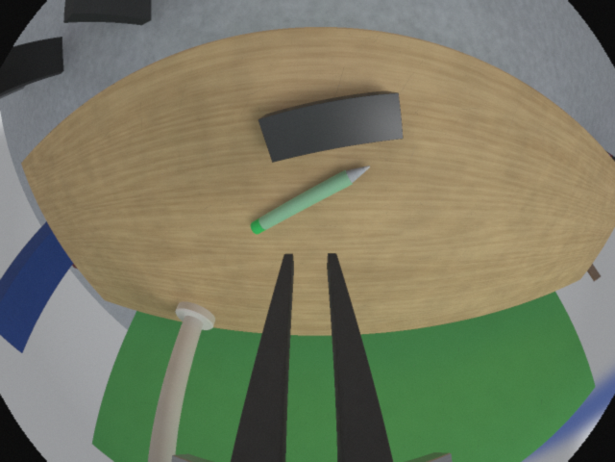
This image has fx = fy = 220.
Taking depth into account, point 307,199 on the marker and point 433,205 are 14.8 cm apart.
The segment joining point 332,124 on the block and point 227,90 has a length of 10.1 cm.
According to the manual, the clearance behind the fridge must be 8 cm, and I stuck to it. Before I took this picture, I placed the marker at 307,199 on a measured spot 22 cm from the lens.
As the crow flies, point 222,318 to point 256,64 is 46.4 cm.
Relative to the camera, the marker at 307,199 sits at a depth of 22 cm.
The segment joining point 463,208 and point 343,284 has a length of 23.1 cm.
